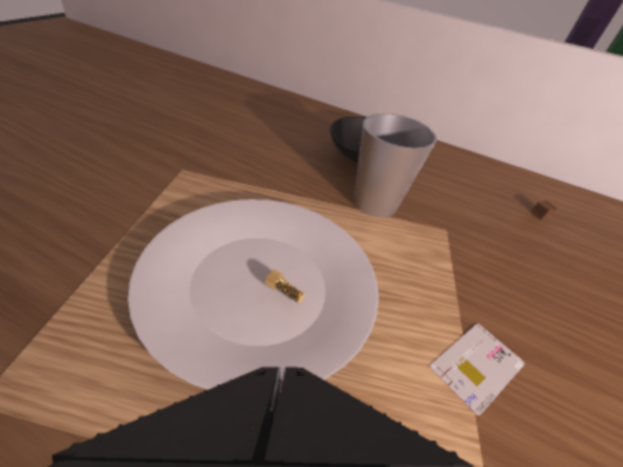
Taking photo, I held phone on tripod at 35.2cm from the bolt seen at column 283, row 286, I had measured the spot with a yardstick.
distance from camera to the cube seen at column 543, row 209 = 53.1cm
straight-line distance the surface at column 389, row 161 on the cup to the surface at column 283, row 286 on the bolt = 19.6cm
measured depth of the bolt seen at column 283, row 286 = 35.2cm
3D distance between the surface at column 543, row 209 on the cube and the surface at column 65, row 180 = 68.4cm
